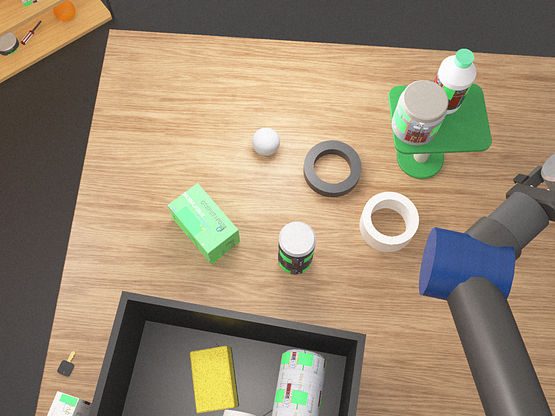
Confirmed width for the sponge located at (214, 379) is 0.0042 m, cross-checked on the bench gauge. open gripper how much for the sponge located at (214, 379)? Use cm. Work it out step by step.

0.0042 m can't be right, so I'll go by the picture.
Distance from the camera ~ 114.4 cm
Opposite edges: (193, 381), (235, 376)
Size in the image = sqrt((235 - 193)**2 + (381 - 376)**2) = 42 px
Focal length ~ 660 px
Physical size = distance from the camera * size in the image / focal length = 114.4 * 42 / 660 = 7.3 cm
